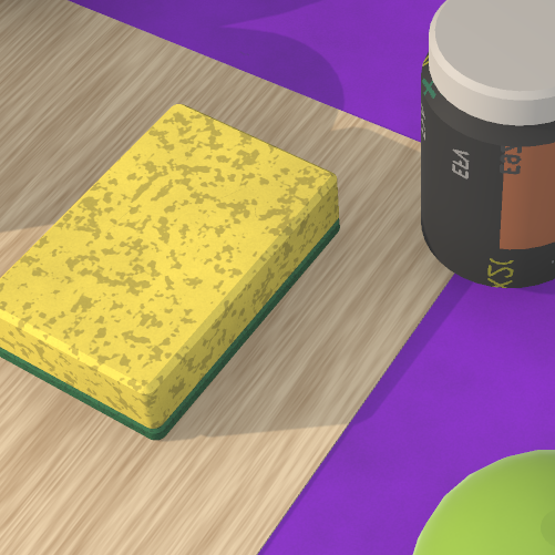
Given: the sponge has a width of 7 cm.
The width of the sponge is 7 cm.
